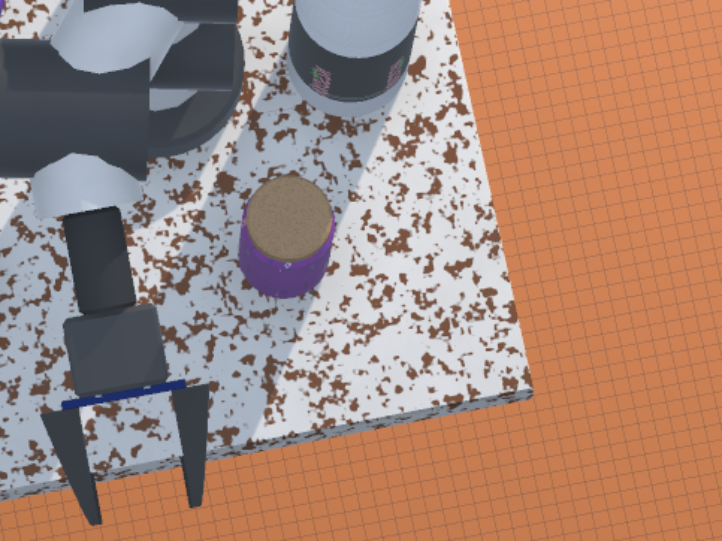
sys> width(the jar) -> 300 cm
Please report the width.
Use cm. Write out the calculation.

300 cm can't be right, so I'll go by the picture.
Distance from the camera ≈ 490.9 cm
Edges: (241, 229), (331, 244)
Size in pixels = √((331 − 241)² + (244 − 229)²) = 91 px
Focal length ≈ 7030 px
Real size = distance from the camera × size in pixels ÷ focal length = 490.9 × 91 ÷ 7030 = 6.4 cm
